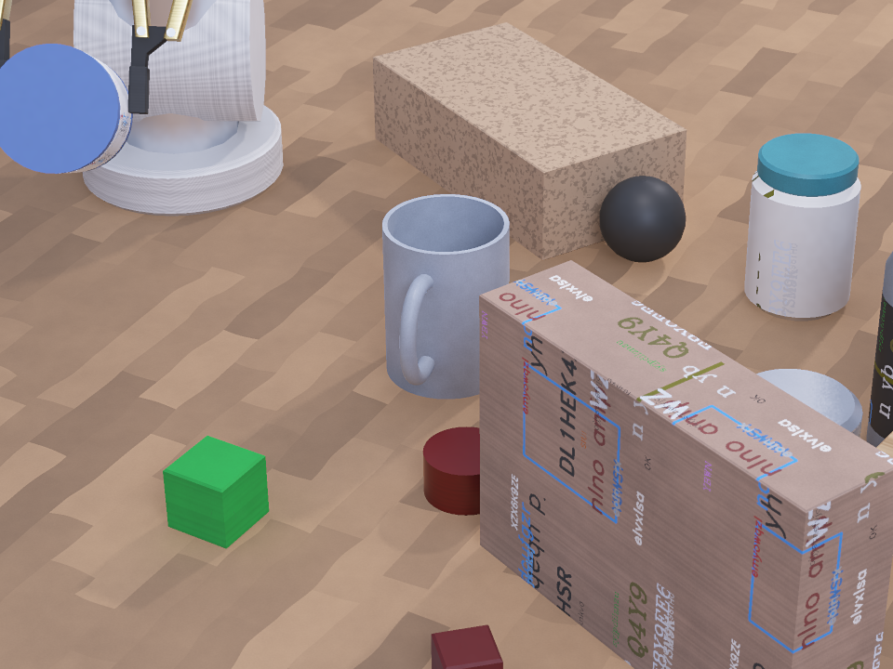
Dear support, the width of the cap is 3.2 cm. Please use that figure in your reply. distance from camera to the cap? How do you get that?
Actual span = 3.2 cm (given)
Opposite edges: (423, 471), (479, 471)
Span in pixels = 479 − 423 = 56 px
Focal length ≈ 2130 px
Depth = focal length × actual span / span in pixels = 2130 × 3.2 / 56 = 121.7 cm
